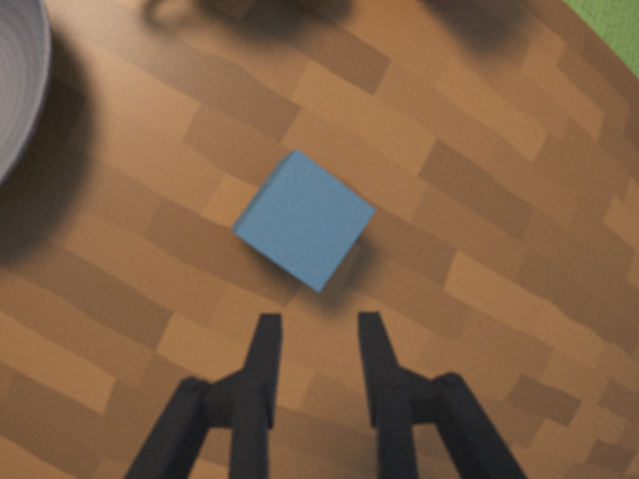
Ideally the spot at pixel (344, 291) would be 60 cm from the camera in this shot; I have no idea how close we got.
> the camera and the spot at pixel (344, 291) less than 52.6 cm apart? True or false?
True.
